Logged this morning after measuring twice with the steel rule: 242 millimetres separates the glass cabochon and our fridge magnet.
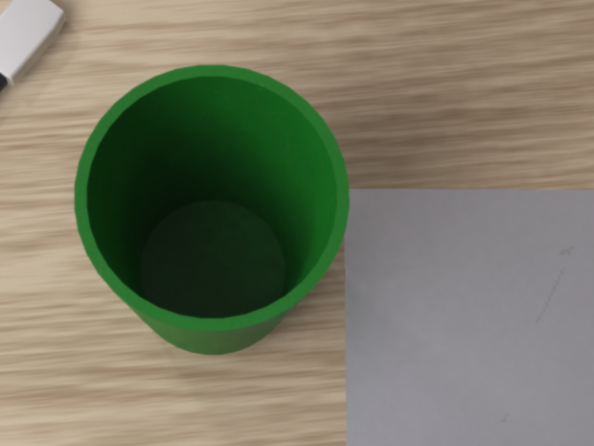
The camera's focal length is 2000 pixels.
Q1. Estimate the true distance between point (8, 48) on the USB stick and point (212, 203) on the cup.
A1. 73 millimetres

